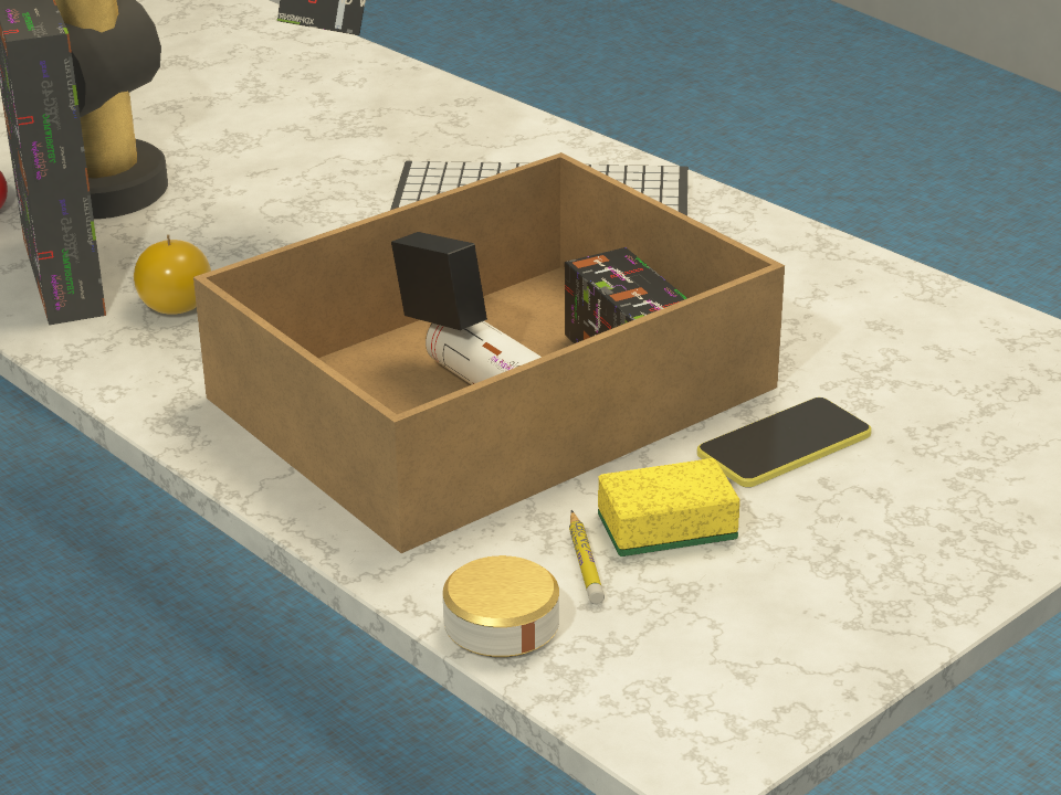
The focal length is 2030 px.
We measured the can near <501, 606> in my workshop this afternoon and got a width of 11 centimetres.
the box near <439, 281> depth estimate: 231 centimetres
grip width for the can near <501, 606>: 11 centimetres
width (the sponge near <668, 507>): 9 centimetres
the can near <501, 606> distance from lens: 194 centimetres
